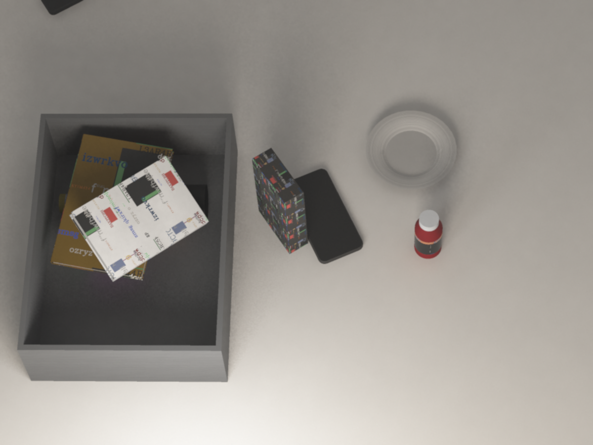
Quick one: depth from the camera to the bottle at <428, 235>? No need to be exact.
2.8 m
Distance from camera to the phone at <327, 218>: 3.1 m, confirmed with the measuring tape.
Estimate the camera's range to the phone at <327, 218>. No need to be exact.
3.1 m
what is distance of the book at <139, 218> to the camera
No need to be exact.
3 m
